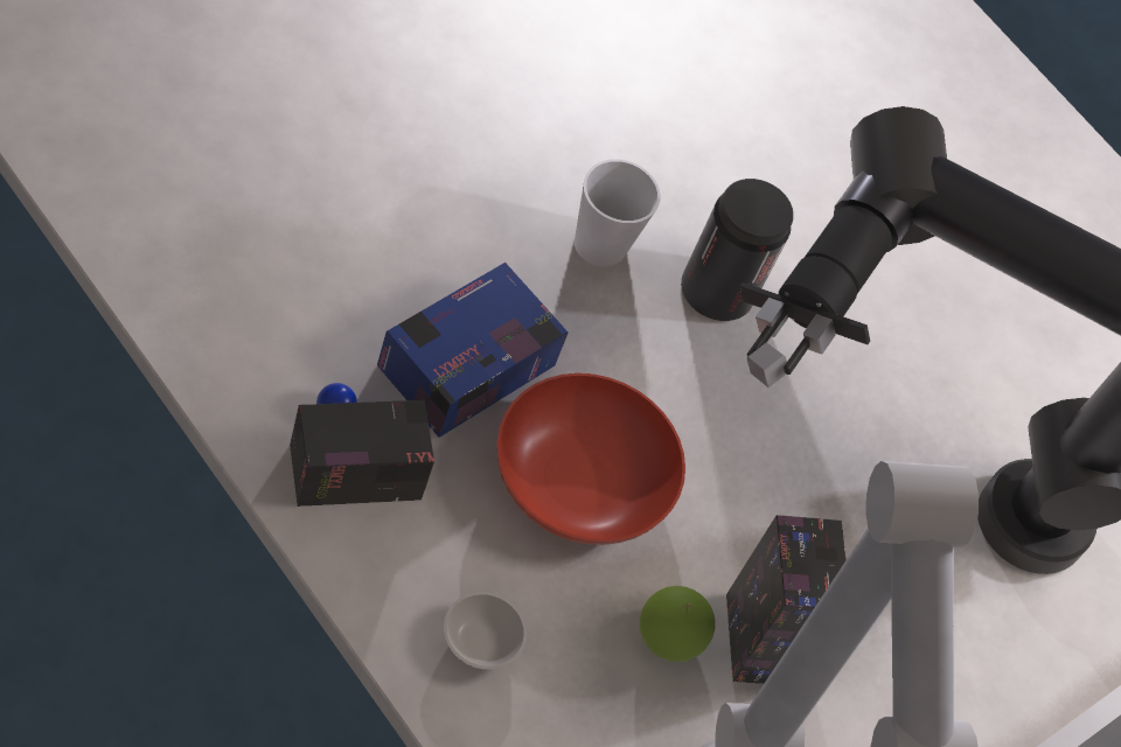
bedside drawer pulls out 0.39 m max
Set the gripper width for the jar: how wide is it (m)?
0.08 m
